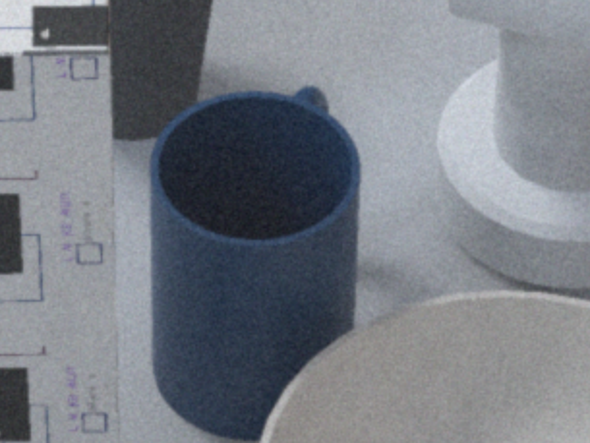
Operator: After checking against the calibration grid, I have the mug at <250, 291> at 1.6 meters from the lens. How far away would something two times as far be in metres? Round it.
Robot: 3.2 meters
